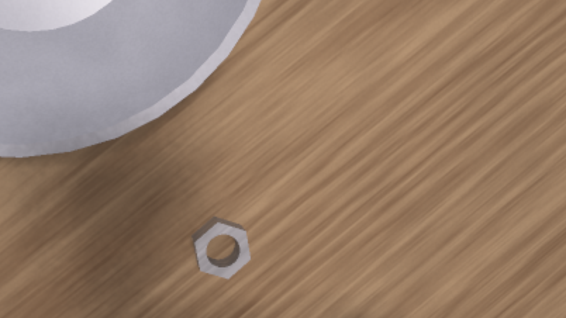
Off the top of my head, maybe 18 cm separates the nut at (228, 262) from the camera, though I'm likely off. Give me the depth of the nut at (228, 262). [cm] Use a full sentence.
Along the camera's viewing axis, the nut at (228, 262) is 20 cm out.

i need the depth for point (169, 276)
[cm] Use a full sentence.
Relative to the camera, point (169, 276) sits at a depth of 20.2 cm.

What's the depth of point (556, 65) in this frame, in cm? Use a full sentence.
In camera coordinates, point (556, 65) has a depth of 22.6 cm.

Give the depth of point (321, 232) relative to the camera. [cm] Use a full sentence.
The distance from the camera to point (321, 232) is 21.3 cm.

